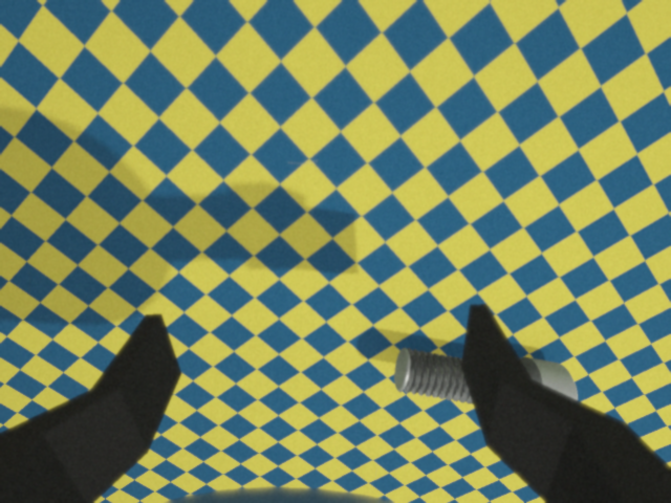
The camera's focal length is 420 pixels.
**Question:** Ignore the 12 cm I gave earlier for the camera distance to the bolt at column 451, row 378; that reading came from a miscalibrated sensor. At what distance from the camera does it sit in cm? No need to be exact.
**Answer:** 15 cm.

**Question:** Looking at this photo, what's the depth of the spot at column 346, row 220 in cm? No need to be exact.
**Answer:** 14 cm.

